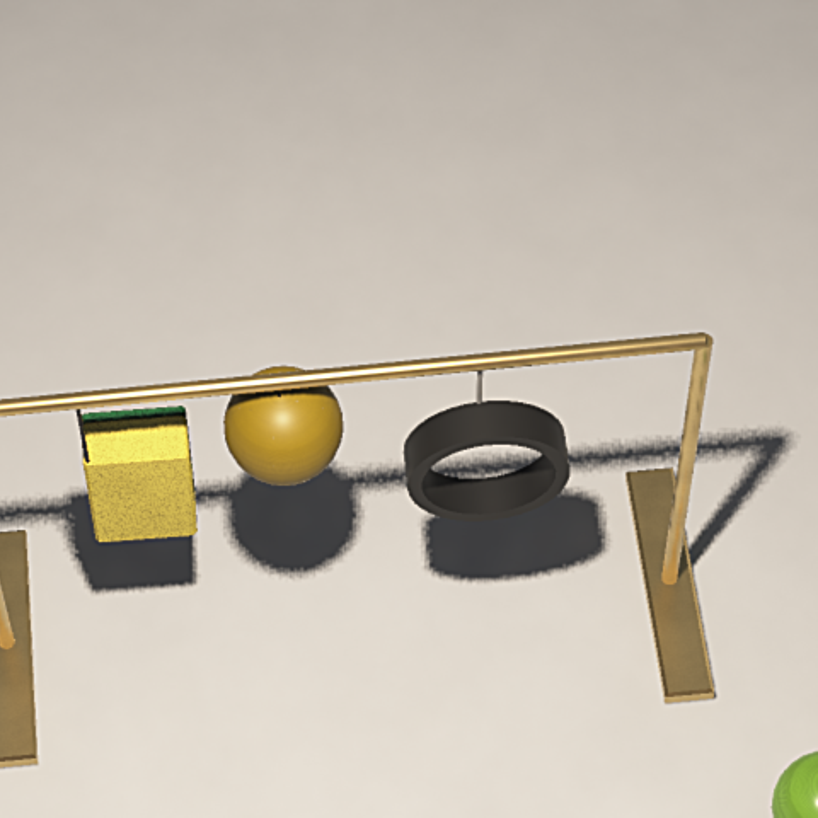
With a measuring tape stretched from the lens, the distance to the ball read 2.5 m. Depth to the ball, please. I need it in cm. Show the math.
Distance ≈ 250.0 cm, as given
No estimate is needed, so the answer is 250.0 cm.
